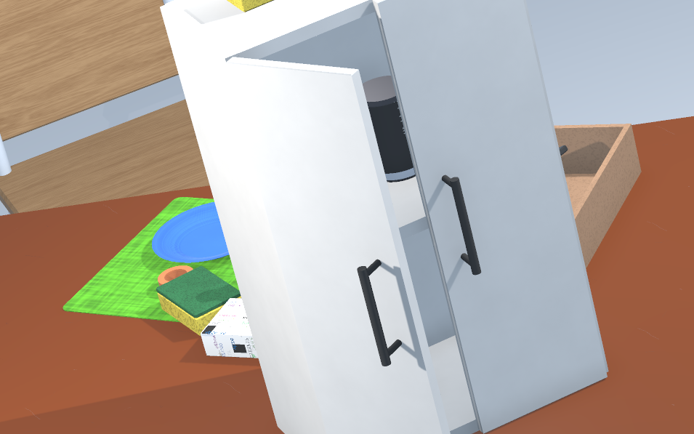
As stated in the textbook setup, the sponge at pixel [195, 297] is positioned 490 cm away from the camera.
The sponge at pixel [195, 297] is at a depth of 490 cm.
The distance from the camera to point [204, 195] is 528 cm.
